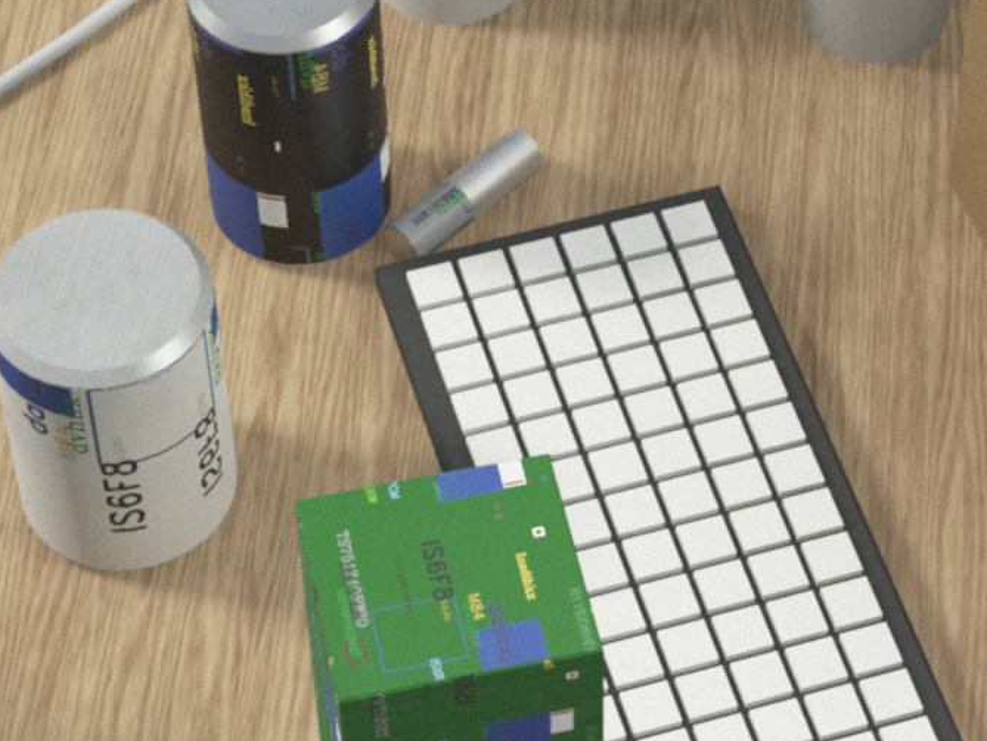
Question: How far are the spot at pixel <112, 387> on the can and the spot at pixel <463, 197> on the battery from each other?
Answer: About 21 cm

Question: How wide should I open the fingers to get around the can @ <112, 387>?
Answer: About 7 cm

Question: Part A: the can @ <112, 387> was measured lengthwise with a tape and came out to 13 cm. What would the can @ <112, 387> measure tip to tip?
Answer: 13 cm

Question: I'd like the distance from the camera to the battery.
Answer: About 139 cm

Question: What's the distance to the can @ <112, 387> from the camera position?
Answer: About 122 cm

